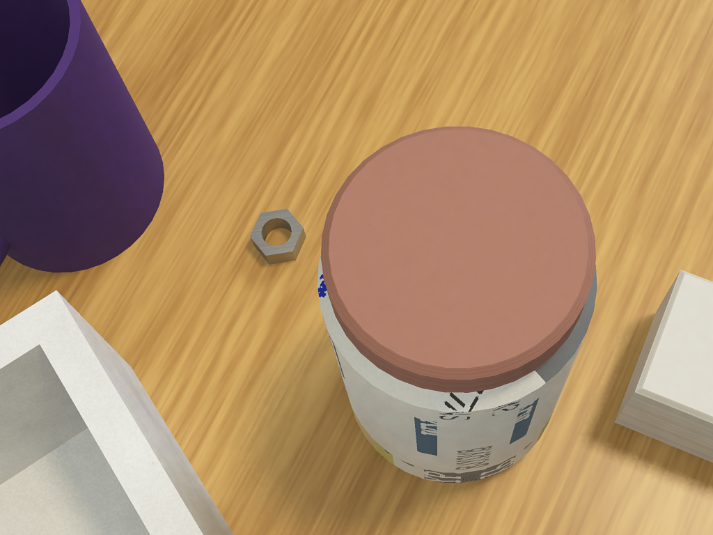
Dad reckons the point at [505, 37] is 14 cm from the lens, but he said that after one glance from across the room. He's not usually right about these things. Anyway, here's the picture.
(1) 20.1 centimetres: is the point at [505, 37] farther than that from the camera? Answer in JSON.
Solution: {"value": true}
